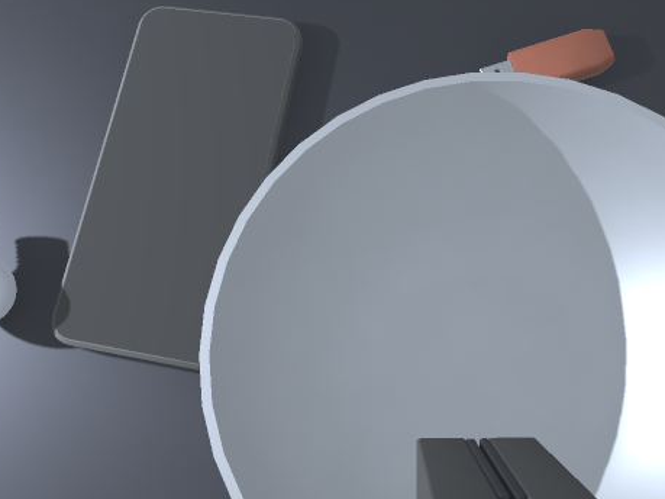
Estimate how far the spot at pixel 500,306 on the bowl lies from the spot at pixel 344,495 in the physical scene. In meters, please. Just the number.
0.084
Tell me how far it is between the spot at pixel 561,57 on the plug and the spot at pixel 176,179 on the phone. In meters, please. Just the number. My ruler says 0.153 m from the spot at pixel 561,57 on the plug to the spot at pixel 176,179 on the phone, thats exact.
0.153
